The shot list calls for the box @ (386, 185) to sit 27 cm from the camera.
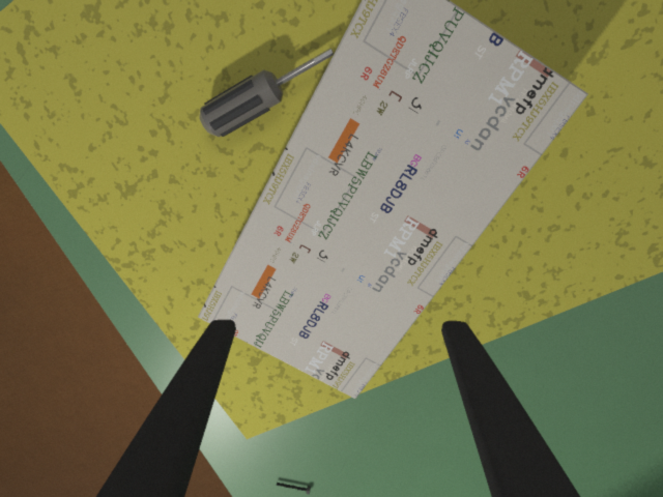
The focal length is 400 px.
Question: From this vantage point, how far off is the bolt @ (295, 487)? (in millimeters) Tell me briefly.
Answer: Roughly 311 mm.

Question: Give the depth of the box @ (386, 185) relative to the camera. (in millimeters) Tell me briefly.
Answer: Somewhere near 192 mm.

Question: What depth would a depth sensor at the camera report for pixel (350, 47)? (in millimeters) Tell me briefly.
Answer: About 173 mm from the camera.

